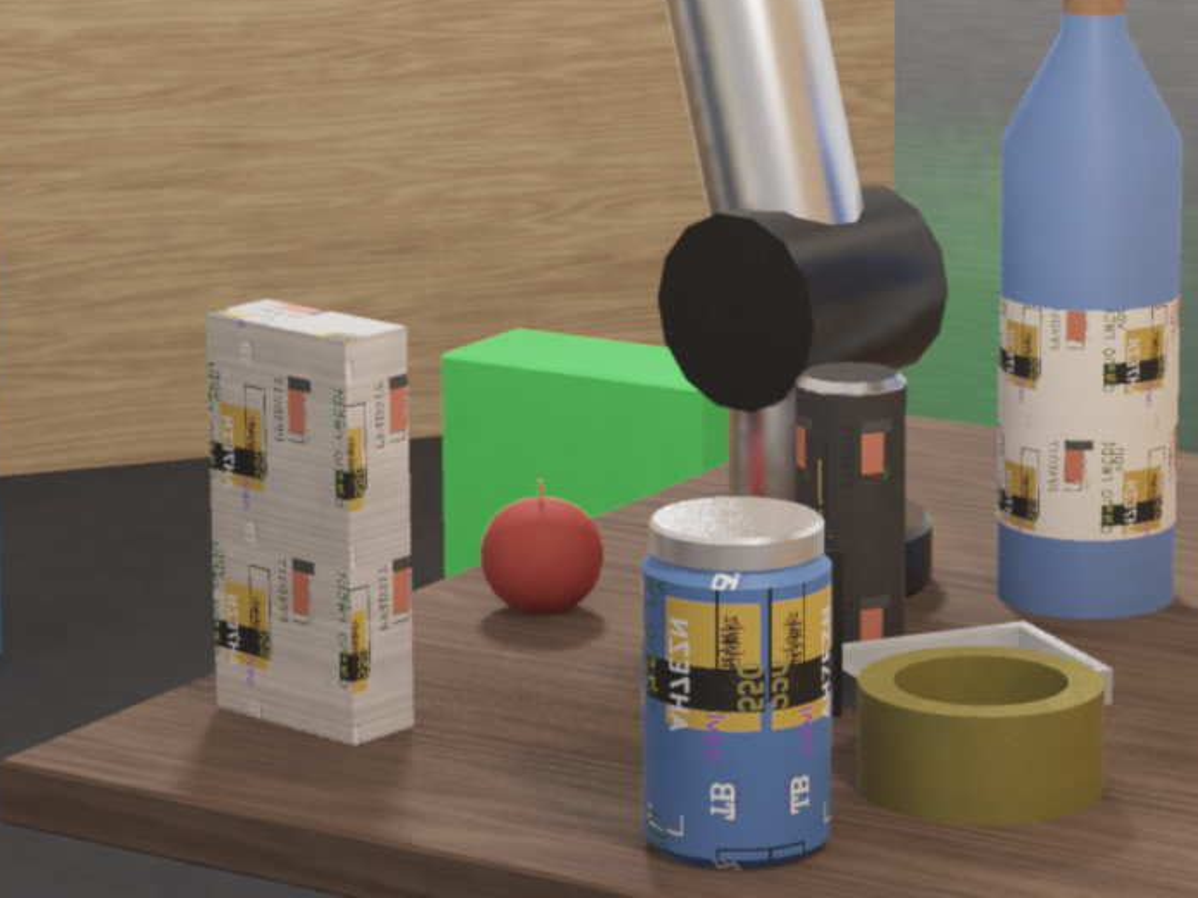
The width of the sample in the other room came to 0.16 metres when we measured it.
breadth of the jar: 0.08 metres.
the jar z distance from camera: 1.85 metres.
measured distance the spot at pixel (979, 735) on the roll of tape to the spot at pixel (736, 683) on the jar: 0.13 metres.
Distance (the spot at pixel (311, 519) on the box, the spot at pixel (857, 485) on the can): 0.28 metres.
